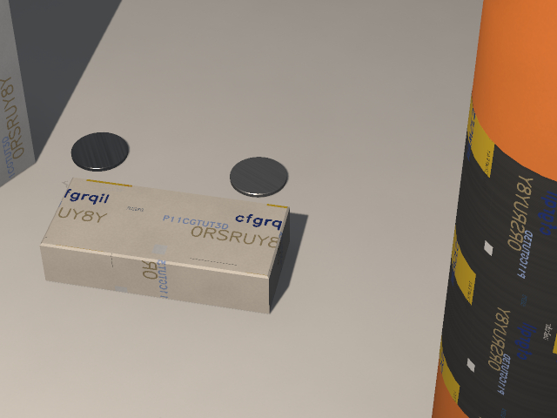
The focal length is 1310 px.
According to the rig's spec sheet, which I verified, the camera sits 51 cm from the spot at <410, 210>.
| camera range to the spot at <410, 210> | 51 cm |
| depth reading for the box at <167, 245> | 47 cm |
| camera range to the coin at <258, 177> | 52 cm |
